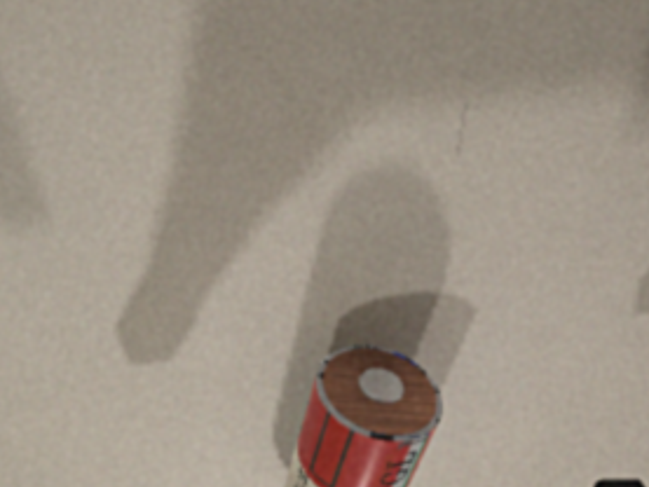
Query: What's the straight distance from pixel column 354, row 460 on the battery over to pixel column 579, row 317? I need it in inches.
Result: 2.3 in
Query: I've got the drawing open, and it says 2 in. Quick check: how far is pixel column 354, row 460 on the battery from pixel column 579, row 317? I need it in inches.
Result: 2 in
